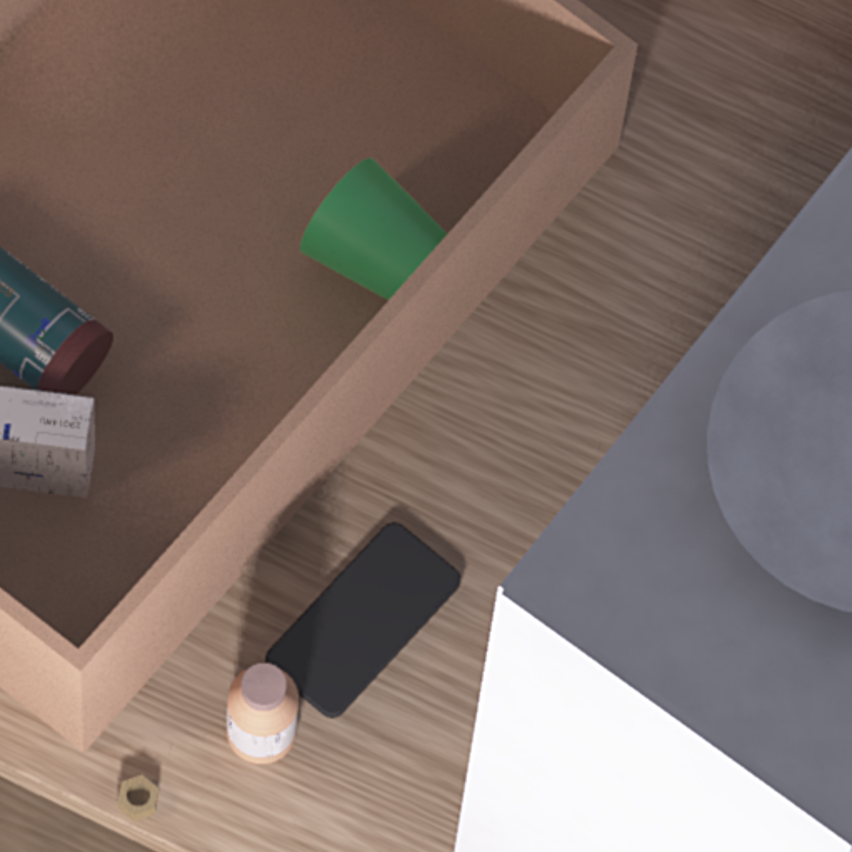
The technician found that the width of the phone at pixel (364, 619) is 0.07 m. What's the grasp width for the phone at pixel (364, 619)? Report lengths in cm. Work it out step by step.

Physical size ≈ 7.0 cm (from the question)
Answer: 7.0 cm
